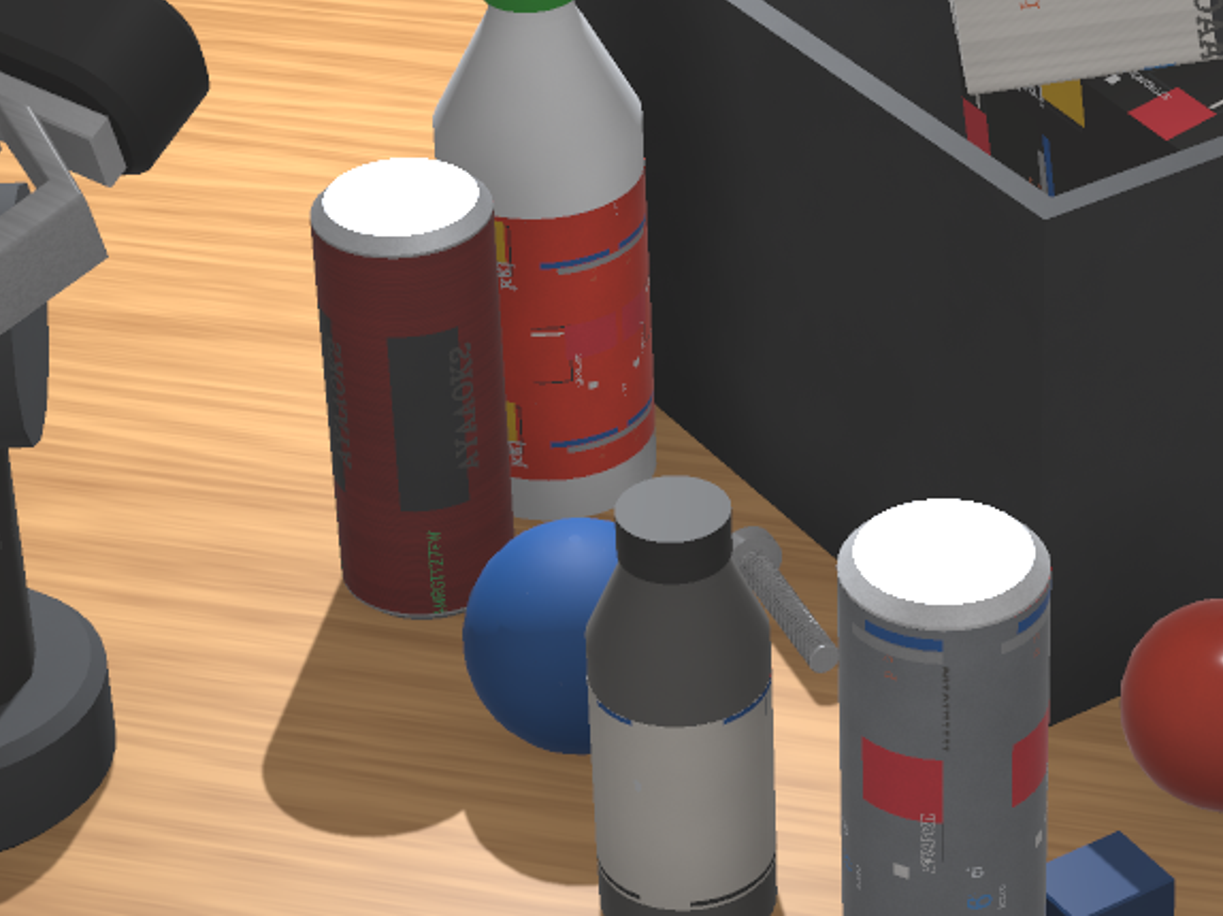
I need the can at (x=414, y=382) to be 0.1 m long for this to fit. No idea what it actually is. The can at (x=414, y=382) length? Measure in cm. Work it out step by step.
Depth ≈ 116.0 cm
Edge pixels: (398, 158), (430, 619)
Span in pixels = √((430 - 398)² + (619 - 158)²) = 462 px
Focal length ≈ 3930 px
Physical span = depth · span in pixels / focal length = 116.0 · 462 / 3930 = 13.6 cm
